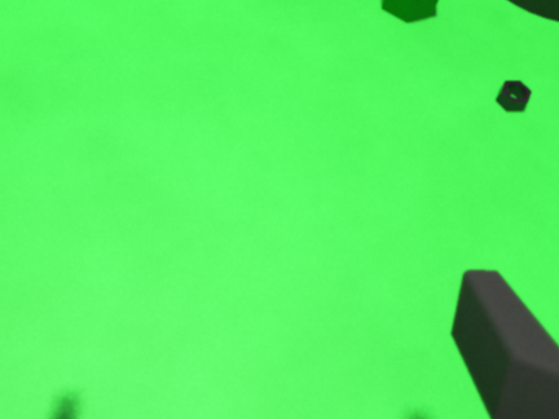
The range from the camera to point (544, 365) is 0.09 m.
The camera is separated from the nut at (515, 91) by 0.275 m.
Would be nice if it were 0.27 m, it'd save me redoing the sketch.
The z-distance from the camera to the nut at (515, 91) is 0.275 m.
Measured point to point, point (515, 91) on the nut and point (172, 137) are 0.157 m apart.
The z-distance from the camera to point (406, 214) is 0.238 m.
